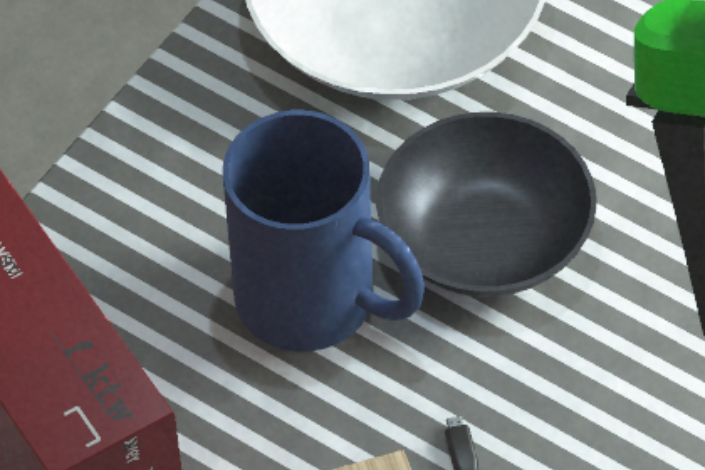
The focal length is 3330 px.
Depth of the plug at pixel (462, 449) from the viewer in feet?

5.4 feet

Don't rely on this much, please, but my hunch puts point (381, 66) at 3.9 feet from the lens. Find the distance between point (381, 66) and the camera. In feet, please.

5.8 feet

